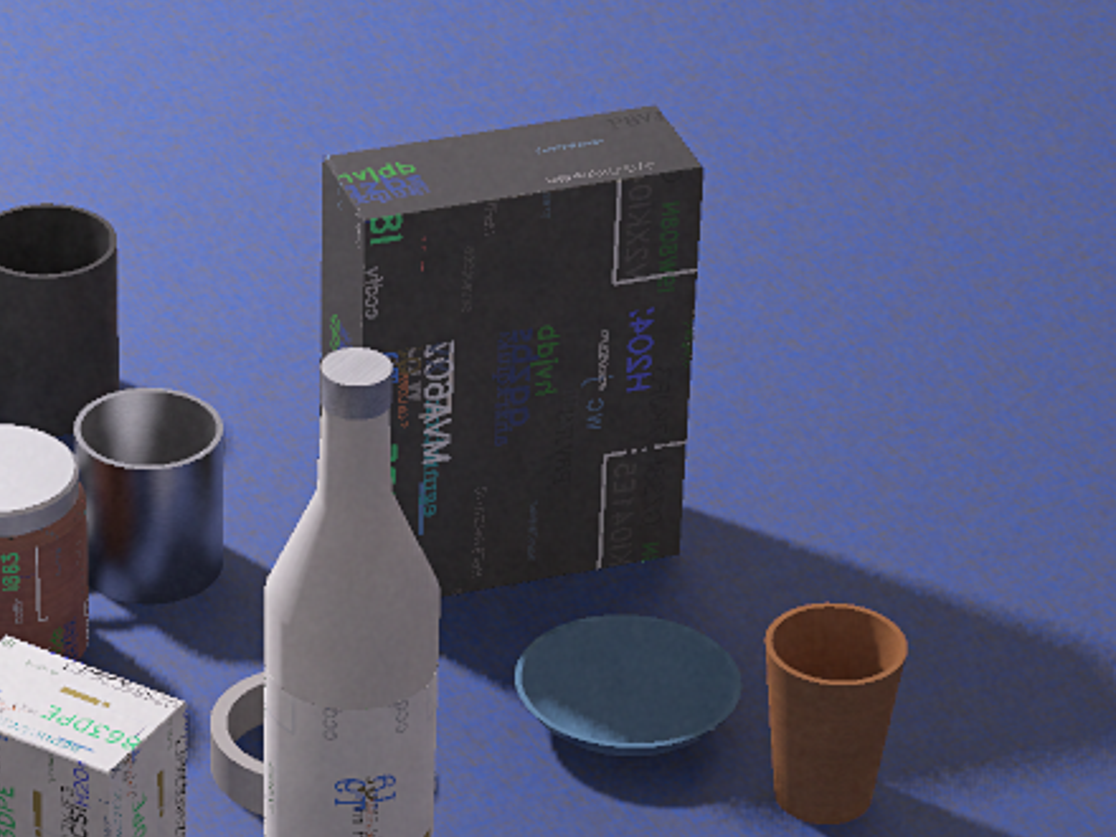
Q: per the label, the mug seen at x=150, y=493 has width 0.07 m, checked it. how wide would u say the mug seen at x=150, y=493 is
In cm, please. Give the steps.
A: Actual size = 7.0 cm (as stated)
So the width is 7.0 cm.
